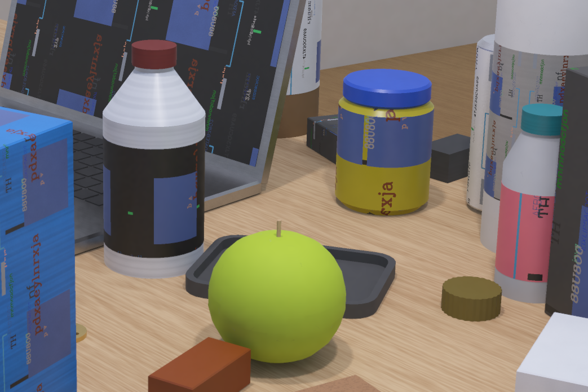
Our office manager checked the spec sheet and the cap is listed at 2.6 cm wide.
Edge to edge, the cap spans 2.6 cm.
